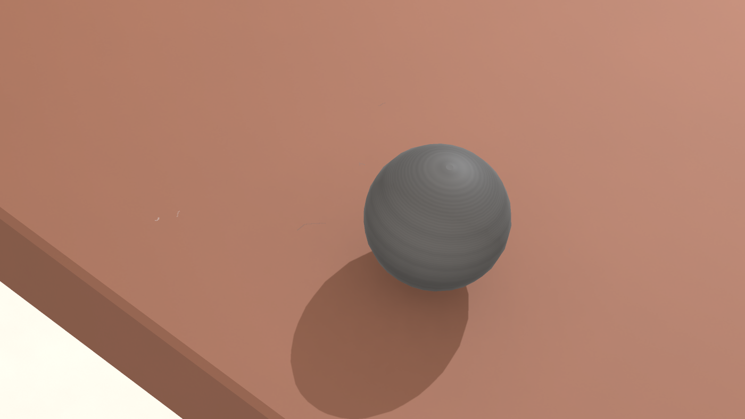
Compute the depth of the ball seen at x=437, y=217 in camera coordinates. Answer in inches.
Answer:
approx. 35.8 inches
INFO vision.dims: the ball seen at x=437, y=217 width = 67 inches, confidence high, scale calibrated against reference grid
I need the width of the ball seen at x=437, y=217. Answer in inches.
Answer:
Roughly 1.7 inches. The 67 inches figure must have the wrong number or unit.
